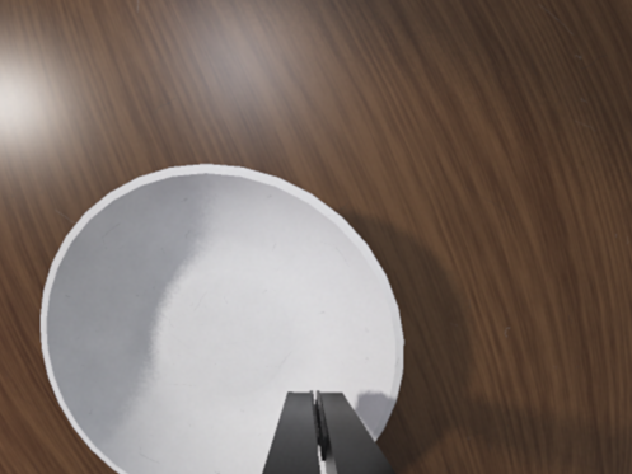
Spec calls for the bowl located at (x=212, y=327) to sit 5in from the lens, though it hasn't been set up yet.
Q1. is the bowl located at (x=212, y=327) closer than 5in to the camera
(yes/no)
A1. no

